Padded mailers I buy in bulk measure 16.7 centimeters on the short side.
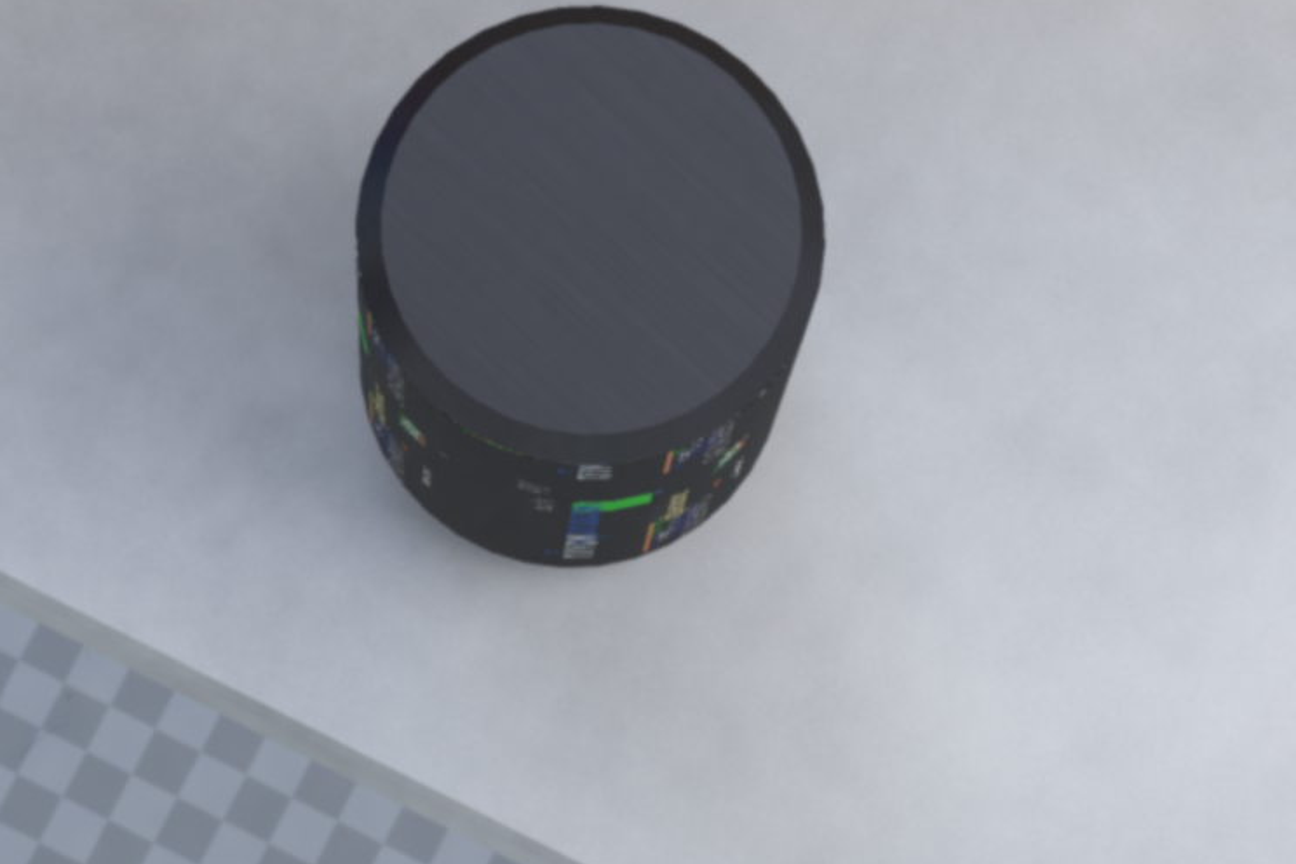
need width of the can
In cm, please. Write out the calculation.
Depth ~ 90.7 cm
Edges: (357, 286), (819, 286)
Apparent size = 819 - 357 = 462 px
Focal length ~ 5780 px
True size = depth * apparent size / focal length = 90.7 * 462 / 5780 = 7.2 cm
